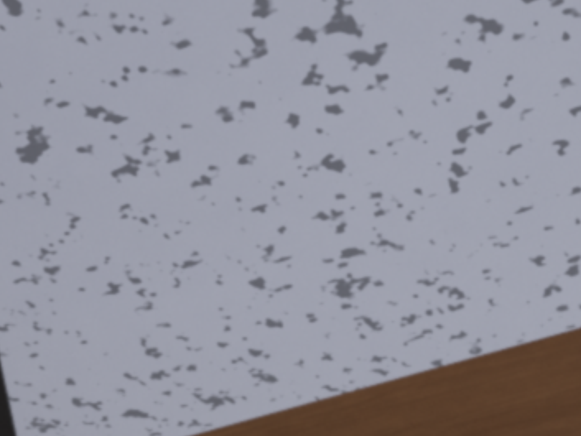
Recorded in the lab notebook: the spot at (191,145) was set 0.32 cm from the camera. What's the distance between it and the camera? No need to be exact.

0.32 cm can't be right. It looks like about 0.32 m.

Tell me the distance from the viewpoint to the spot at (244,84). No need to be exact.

0.3 m

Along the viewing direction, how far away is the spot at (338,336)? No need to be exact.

0.4 m

